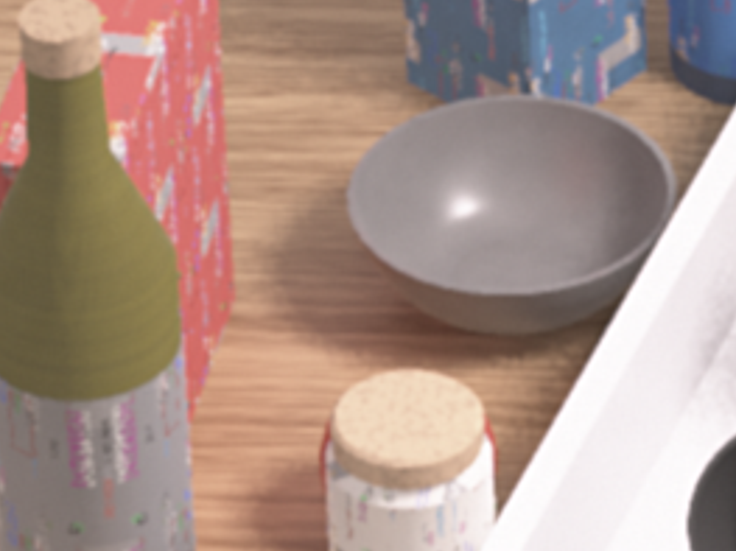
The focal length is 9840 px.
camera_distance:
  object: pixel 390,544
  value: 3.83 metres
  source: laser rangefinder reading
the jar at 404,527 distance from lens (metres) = 3.82
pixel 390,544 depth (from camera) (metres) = 3.83
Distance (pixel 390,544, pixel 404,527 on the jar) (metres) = 0.01
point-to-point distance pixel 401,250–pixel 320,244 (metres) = 0.05
